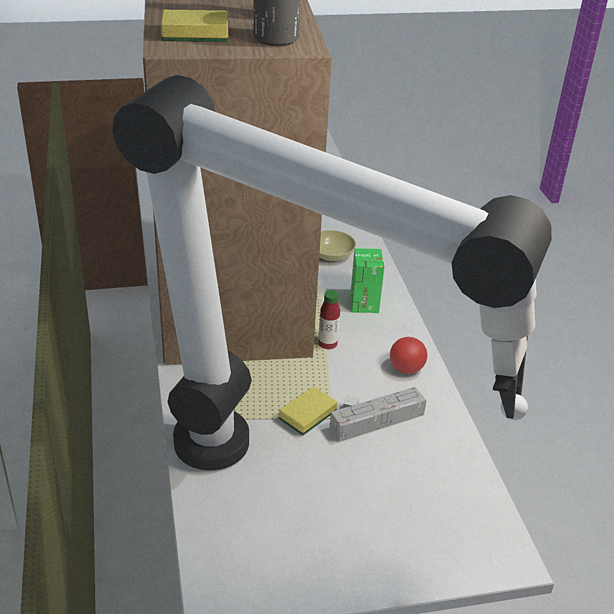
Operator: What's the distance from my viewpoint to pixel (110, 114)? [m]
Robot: 3.07 m
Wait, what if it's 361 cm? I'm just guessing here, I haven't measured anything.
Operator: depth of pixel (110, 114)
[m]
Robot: 3.07 m
